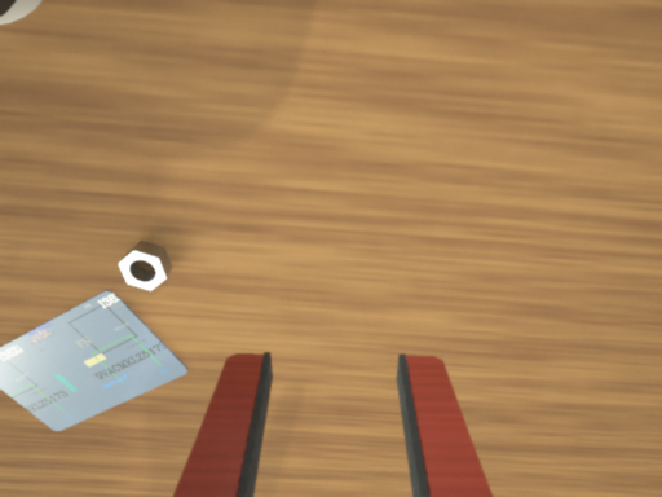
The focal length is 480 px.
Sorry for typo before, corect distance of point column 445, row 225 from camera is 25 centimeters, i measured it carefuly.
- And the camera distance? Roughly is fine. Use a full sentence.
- Relative to the camera, point column 445, row 225 sits at a depth of 25 centimeters.
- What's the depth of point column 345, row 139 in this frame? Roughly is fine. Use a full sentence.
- The depth of point column 345, row 139 is 23 centimeters.
